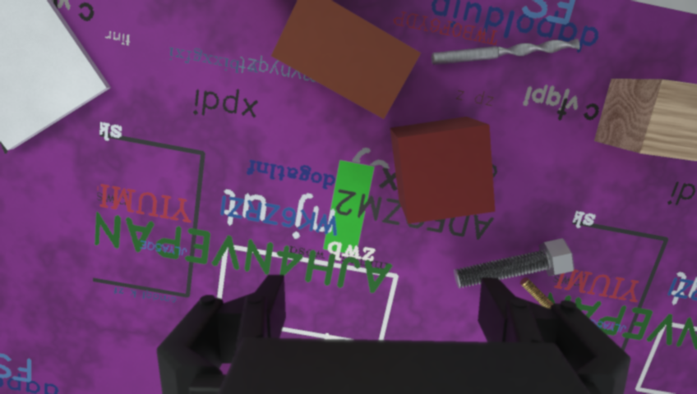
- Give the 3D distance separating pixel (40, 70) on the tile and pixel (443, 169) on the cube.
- 21.5 cm
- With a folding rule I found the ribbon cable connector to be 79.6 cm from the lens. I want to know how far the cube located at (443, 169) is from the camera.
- 21.3 cm
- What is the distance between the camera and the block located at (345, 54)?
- 19.9 cm
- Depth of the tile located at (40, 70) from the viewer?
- 23.8 cm
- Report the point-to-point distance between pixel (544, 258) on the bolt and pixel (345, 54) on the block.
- 15.9 cm
